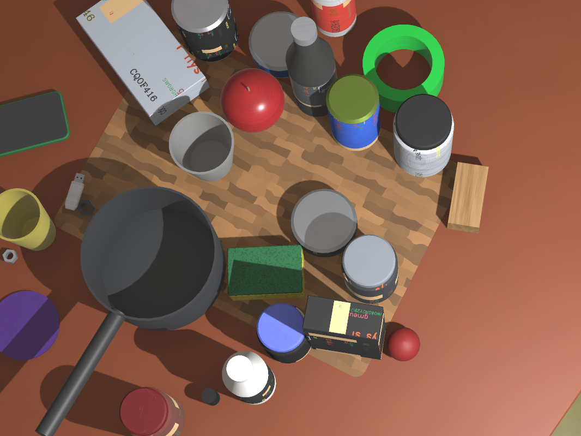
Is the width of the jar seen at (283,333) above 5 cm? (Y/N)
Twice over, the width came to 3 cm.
N.

